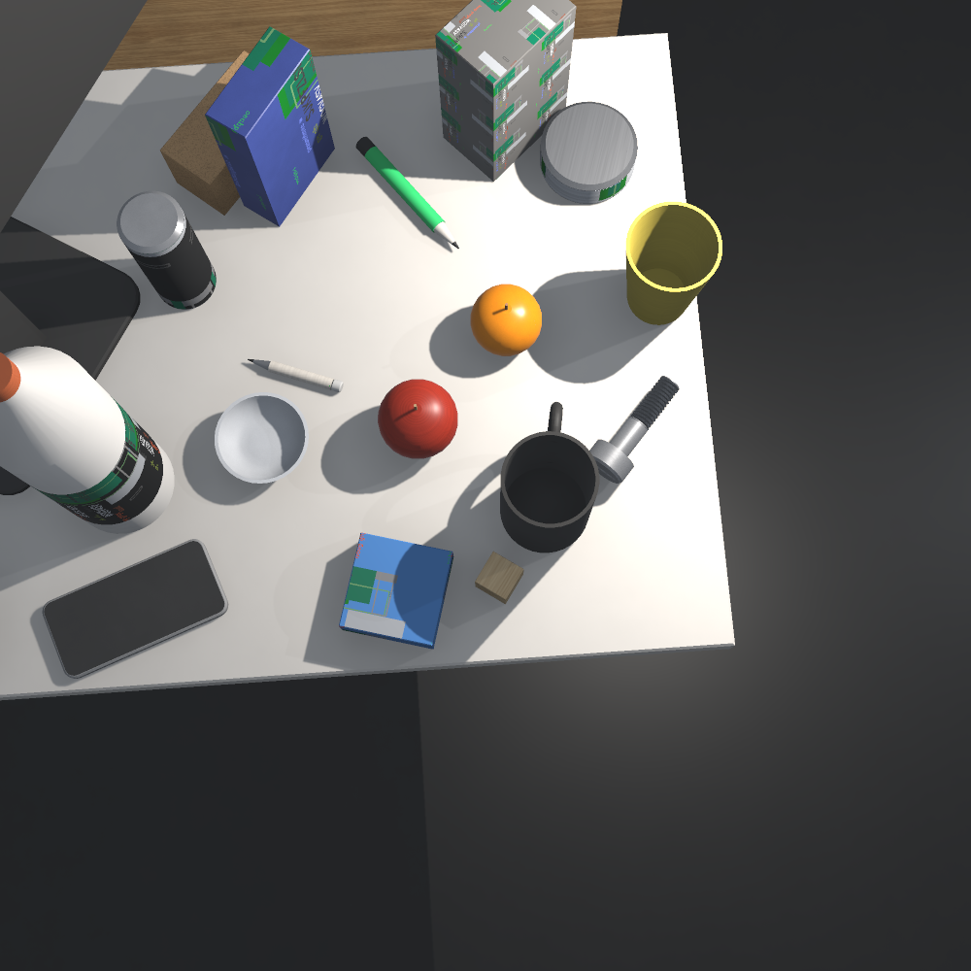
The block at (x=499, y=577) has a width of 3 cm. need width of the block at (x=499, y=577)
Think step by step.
Real size = 3.0 cm, as given
There's nothing to calculate: the width is 3.0 cm.
